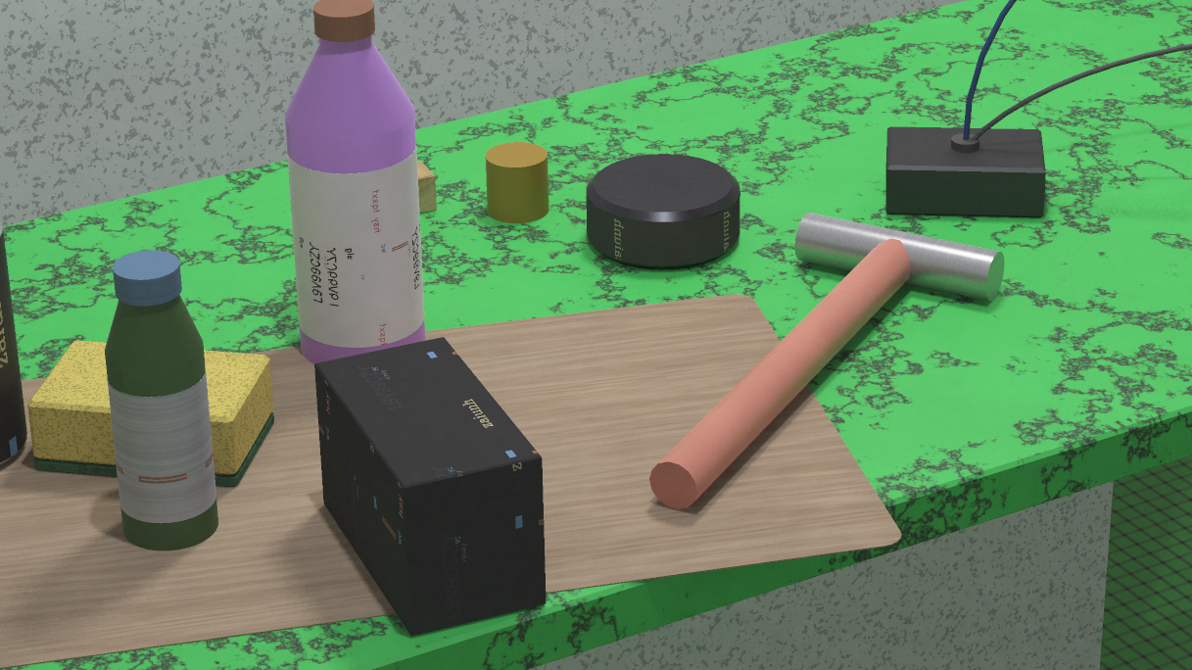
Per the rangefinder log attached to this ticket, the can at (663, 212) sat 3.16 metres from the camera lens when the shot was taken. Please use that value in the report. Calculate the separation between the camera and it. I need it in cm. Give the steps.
Depth ≈ 316.0 cm (your figure)
Answer: 316.0 cm
